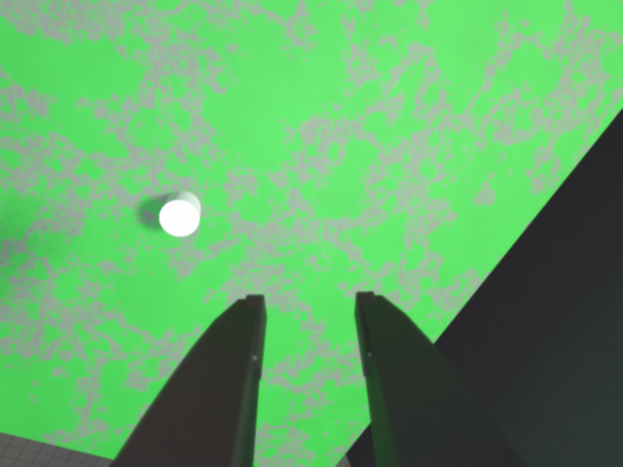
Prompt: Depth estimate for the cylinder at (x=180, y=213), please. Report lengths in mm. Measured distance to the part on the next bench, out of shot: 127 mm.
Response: Approximately 294 mm.

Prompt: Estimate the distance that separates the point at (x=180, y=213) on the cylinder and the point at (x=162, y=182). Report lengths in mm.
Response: That's roughly 45 mm.

